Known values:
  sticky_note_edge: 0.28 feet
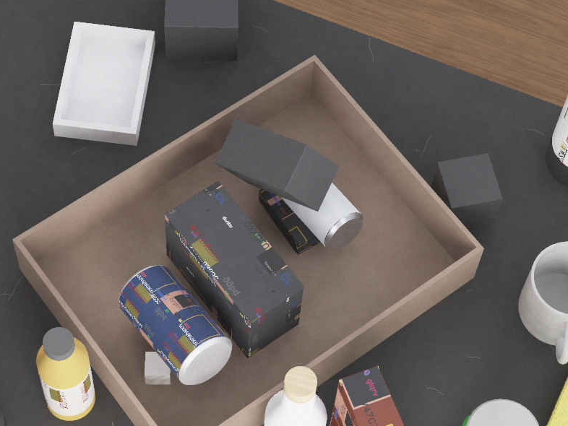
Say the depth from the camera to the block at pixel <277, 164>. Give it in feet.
5.4
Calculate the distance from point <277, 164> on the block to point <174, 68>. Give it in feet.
0.9
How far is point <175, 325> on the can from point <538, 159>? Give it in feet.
1.6
